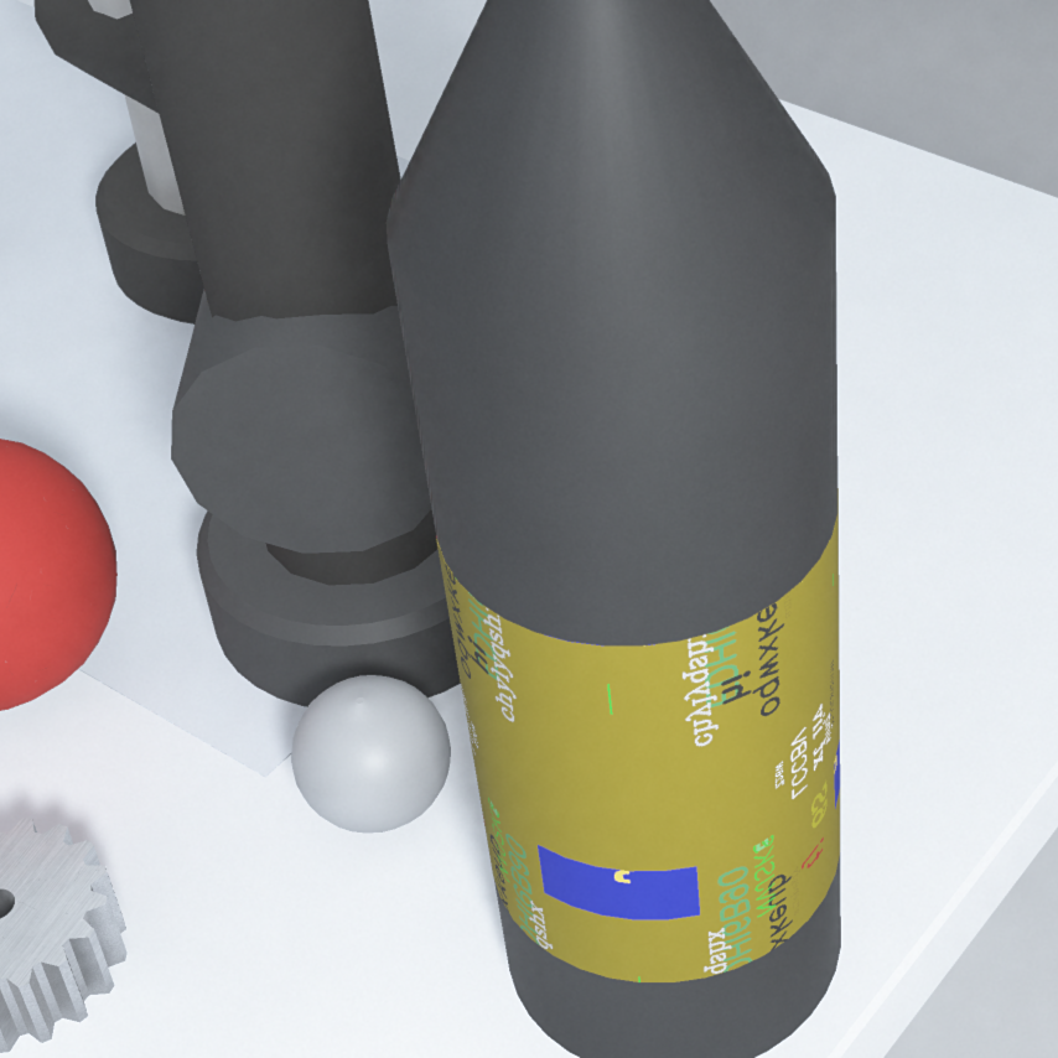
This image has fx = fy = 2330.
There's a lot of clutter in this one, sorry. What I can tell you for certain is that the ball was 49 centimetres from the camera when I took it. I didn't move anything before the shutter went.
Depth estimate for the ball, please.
49 centimetres
